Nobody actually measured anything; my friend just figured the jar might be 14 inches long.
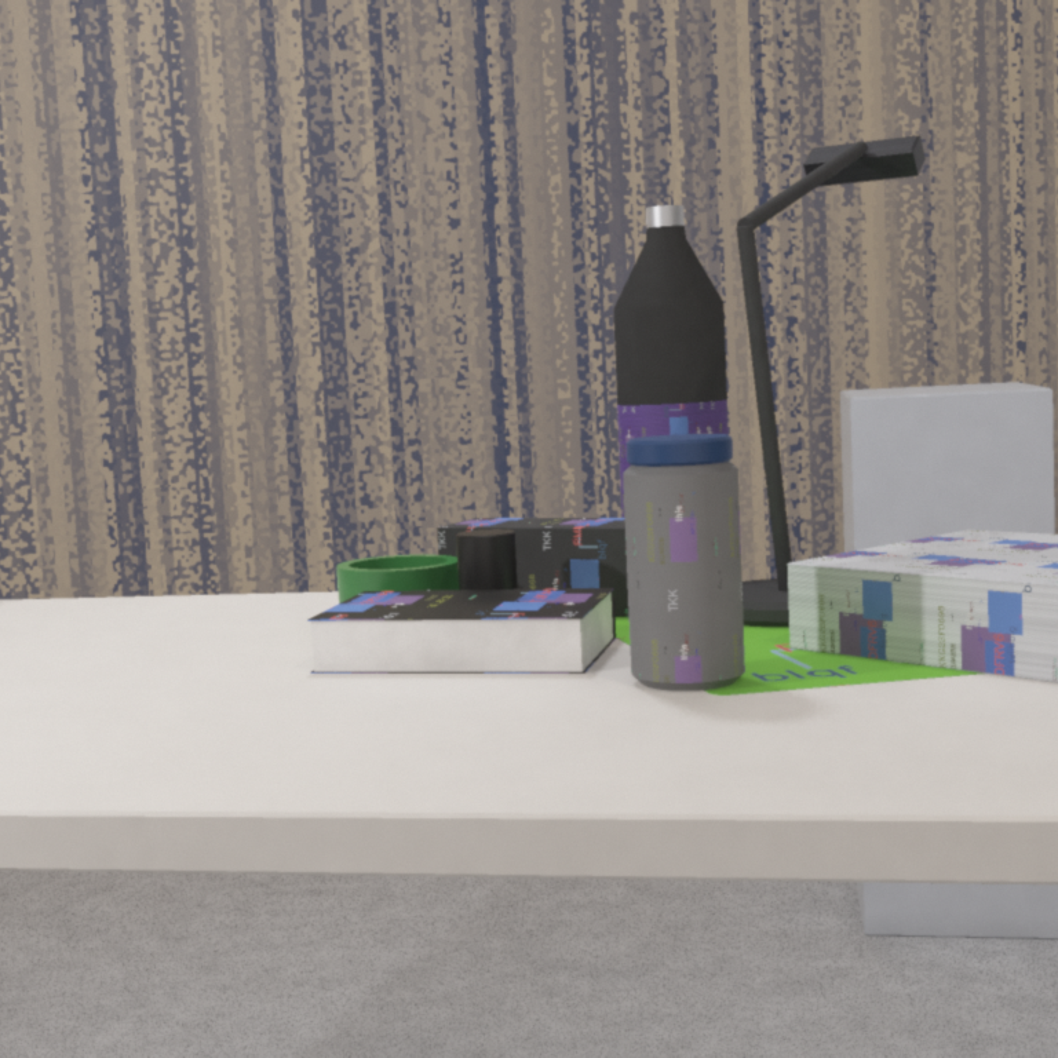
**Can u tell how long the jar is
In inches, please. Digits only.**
5.9

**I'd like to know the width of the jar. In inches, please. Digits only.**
2.6

